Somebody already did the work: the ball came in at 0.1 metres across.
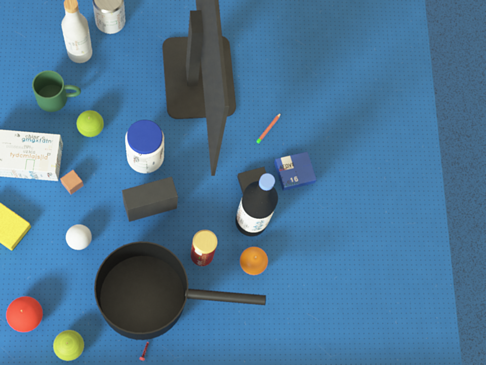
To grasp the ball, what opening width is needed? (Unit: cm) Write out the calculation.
Physical span = 10.0 cm (as stated)
Answer: 10.0 cm
